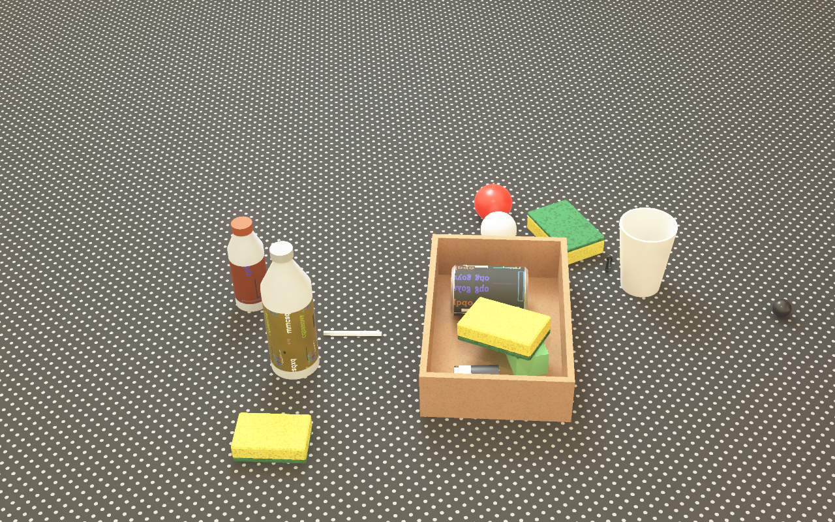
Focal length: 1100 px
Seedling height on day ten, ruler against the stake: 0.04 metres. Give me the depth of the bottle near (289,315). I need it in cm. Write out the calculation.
Actual span: about 6.6 cm
Opposite edges: (263, 313), (313, 306)
Span in pixels = sqrt((313 - 263)^2 + (313 - 306)^2) = 50 px
Depth = focal length * actual span / span in pixels = 1100 * 6.6 / 50 = 145.2 cm
